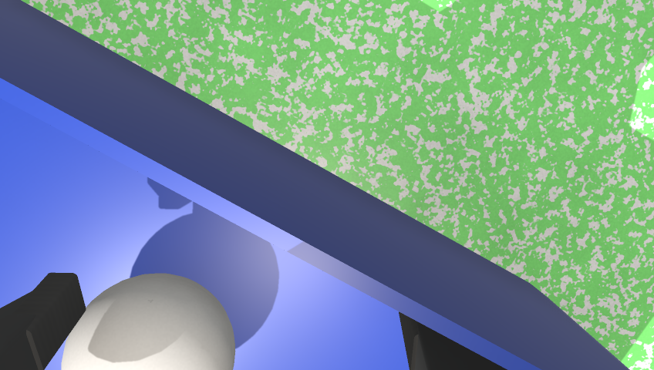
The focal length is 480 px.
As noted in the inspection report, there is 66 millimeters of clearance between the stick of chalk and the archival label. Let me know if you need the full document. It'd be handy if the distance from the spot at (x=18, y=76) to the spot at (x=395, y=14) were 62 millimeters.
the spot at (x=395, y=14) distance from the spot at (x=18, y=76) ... 111 millimeters
